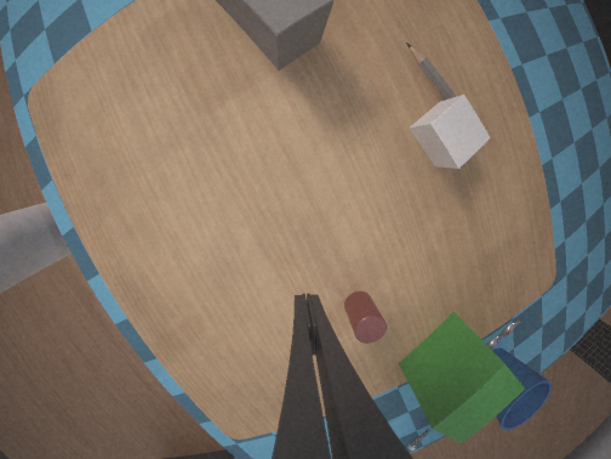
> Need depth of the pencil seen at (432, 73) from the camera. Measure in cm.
Approximately 19 cm.
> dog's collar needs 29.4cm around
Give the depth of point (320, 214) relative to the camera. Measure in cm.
Approximately 21.9 cm.
